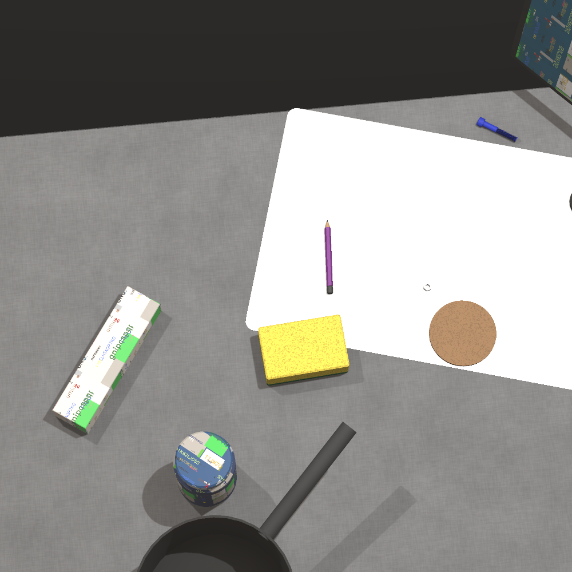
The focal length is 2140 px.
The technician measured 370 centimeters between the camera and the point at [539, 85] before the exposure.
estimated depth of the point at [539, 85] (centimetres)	370
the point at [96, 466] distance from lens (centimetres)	277
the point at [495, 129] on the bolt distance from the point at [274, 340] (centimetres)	42
